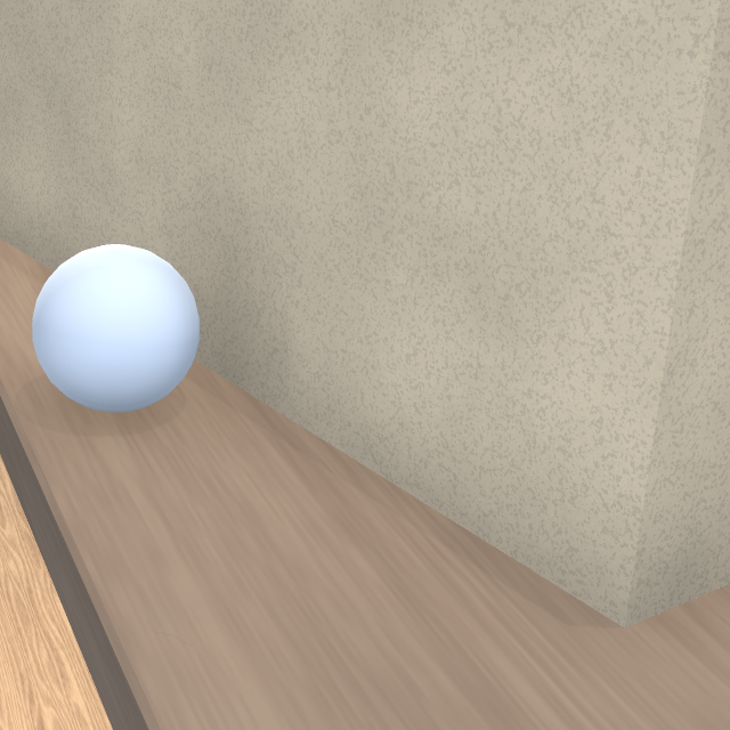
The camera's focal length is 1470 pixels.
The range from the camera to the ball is 0.469 m.
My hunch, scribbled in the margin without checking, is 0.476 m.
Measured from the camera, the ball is 0.469 m away.
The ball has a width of 0.055 m.
